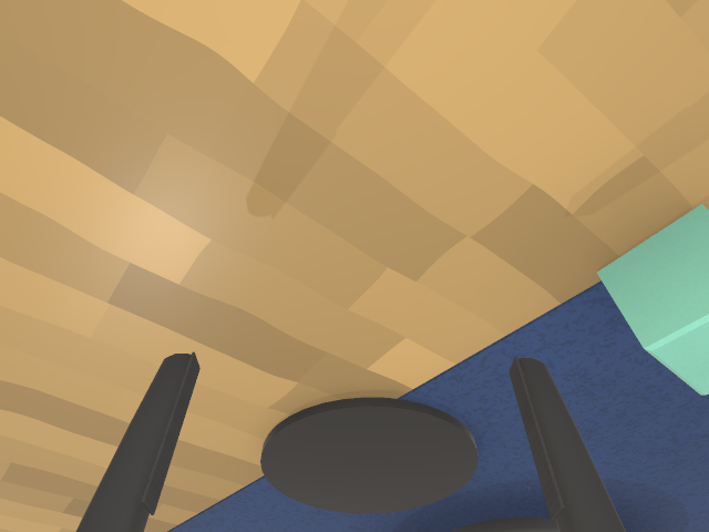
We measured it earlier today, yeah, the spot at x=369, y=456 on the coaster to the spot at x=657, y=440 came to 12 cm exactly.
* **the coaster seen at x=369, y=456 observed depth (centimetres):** 19.2
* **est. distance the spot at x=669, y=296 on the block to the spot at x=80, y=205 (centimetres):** 15
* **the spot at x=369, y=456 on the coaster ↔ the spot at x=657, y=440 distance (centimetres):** 12
